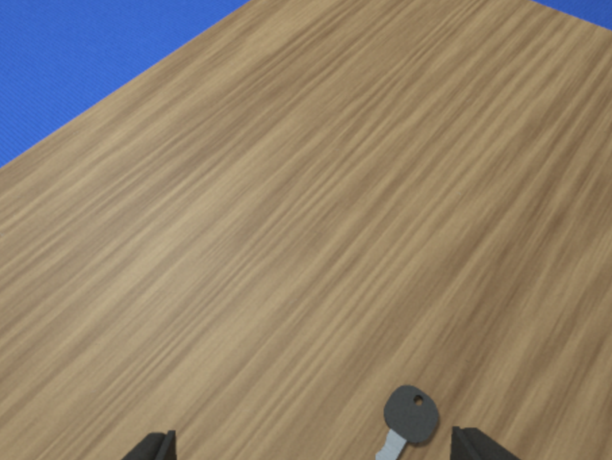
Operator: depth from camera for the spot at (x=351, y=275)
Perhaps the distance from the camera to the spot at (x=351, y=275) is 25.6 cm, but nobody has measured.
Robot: Close to 19.8 cm.
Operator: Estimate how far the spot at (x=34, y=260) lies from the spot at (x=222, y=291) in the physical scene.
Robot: Roughly 9.6 cm.
